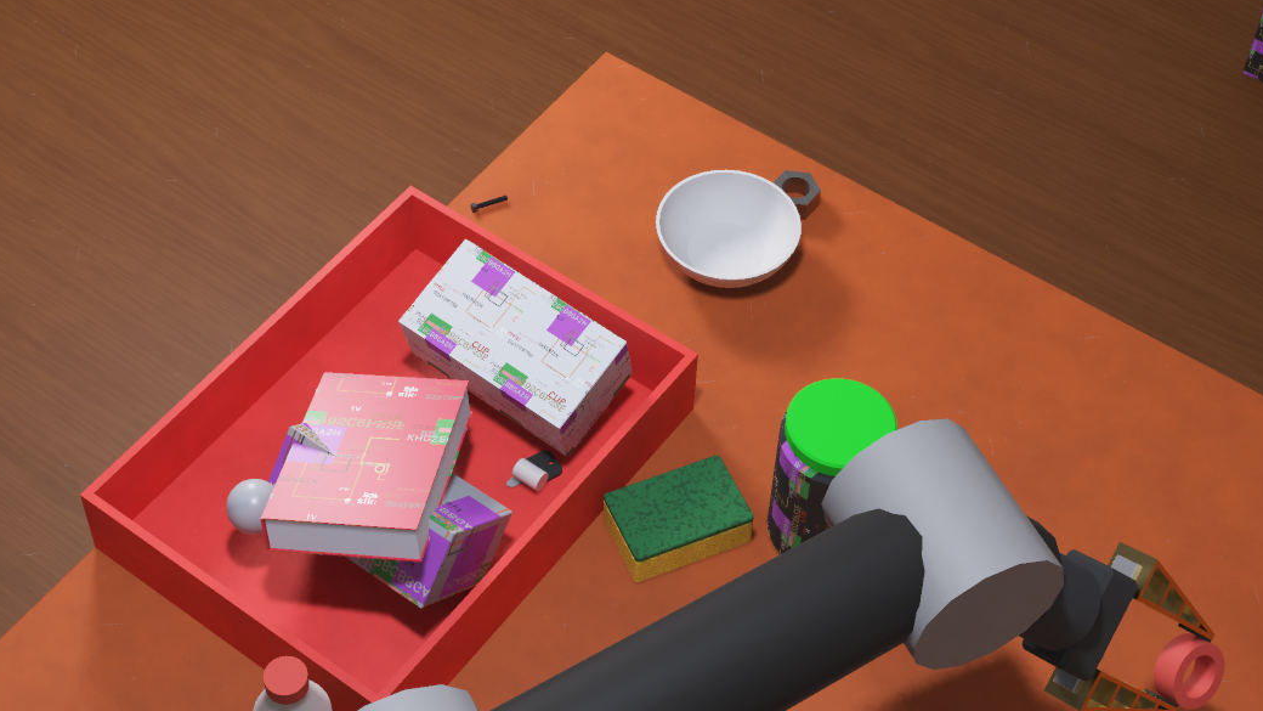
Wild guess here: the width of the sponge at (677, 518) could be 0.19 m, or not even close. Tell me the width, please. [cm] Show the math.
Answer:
Distance from the camera ≈ 175.4 cm
Opposite edges: (662, 474), (694, 562)
Size in pixels = sqrt((694 - 662)^2 + (562 - 474)^2) = 94 px
Focal length ≈ 2230 px
Real size = distance from the camera * size in pixels / focal length = 175.4 * 94 / 2230 = 7.4 cm
